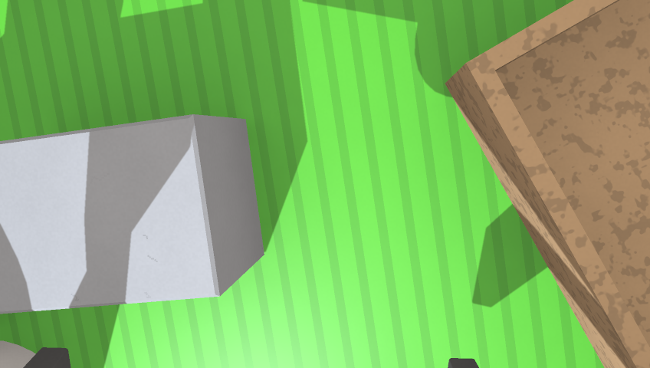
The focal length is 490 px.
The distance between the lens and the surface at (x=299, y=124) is 15.1 cm.
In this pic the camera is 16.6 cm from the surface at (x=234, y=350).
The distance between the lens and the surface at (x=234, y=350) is 16.6 cm.
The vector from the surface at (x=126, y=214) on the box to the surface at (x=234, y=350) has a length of 7 cm.
